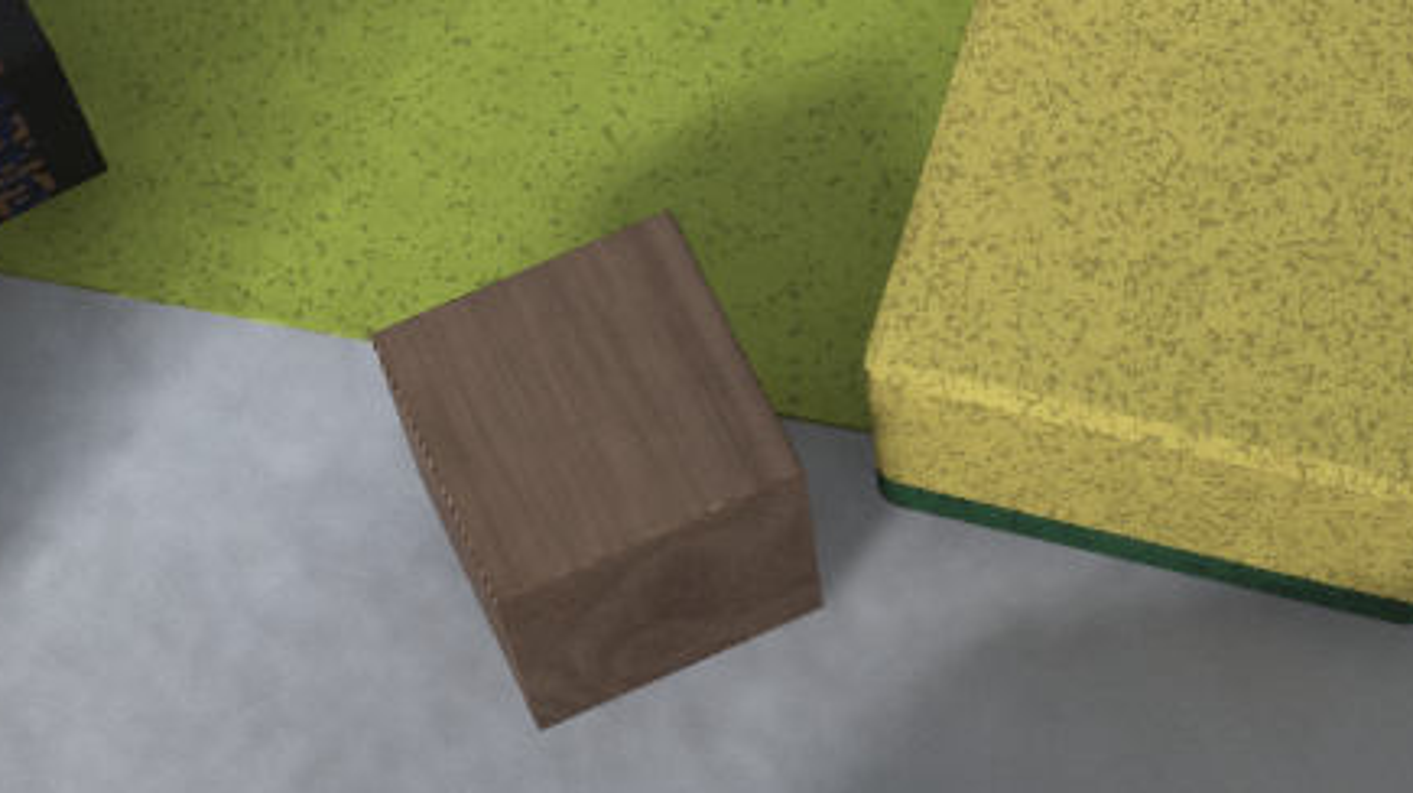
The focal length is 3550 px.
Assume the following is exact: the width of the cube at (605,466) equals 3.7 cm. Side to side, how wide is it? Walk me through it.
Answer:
Physical size ≈ 3.7 cm (from the question)
No estimate is needed, so the answer is 3.7 cm.
